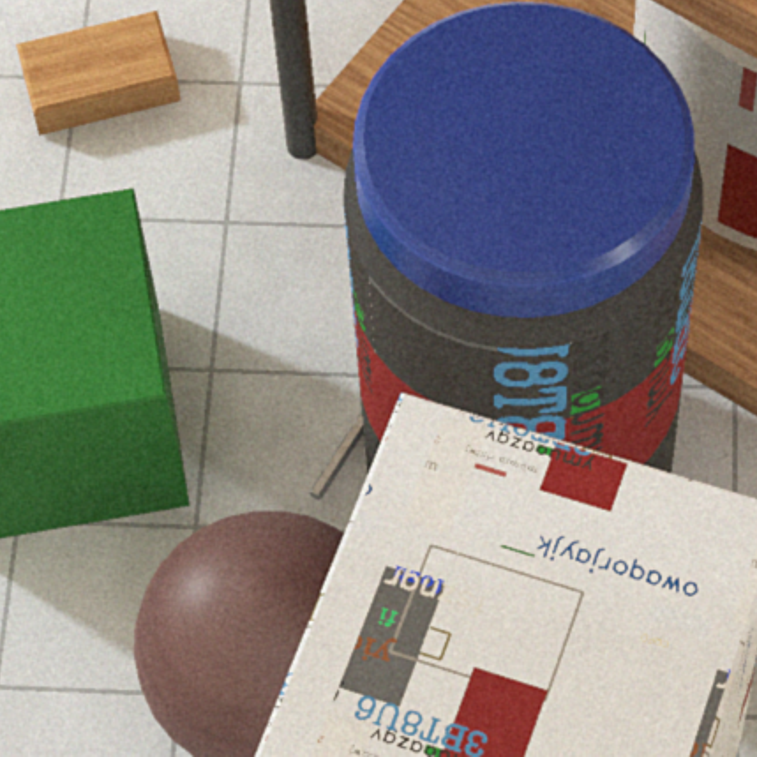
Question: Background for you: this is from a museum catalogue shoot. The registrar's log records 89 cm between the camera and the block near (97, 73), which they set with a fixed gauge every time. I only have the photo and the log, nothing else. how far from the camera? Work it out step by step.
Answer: Distance: about 89.0 cm, as given
No estimate is needed, so the answer is 89.0 cm.
